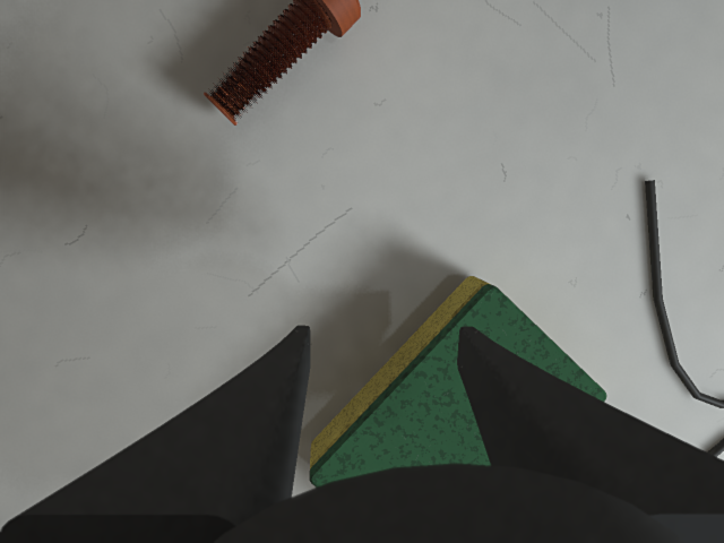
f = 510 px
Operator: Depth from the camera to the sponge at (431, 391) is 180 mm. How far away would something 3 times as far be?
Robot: That comes to 540 mm.
